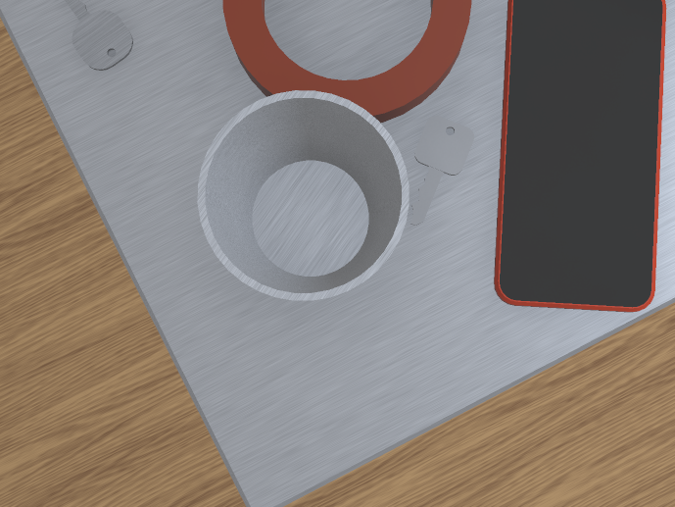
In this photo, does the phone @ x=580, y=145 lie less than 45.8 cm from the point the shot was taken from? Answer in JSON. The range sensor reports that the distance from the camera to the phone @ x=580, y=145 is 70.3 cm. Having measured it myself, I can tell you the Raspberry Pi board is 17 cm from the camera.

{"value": false}

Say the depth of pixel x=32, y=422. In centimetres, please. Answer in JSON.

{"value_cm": 143.3}

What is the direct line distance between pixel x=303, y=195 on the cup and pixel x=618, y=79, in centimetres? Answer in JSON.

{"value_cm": 15.1}

